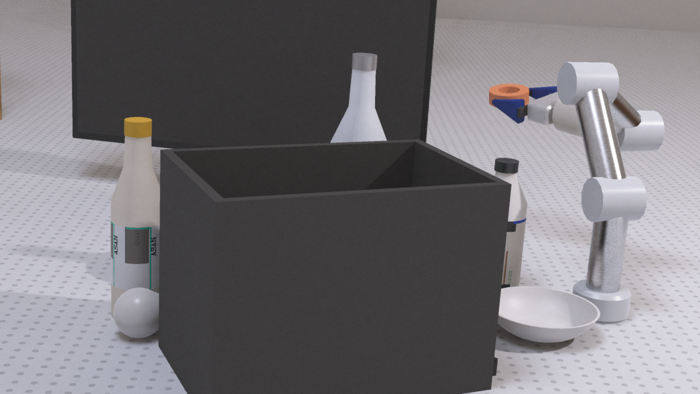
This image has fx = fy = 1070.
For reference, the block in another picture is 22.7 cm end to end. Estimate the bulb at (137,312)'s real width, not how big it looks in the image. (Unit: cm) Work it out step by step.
Depth ~ 116.0 cm
Edges: (113, 312), (158, 312)
Span in pixels = 158 - 113 = 45 px
Actual span = depth * span in pixels / focal length = 116.0 * 45 / 1070 = 4.9 cm
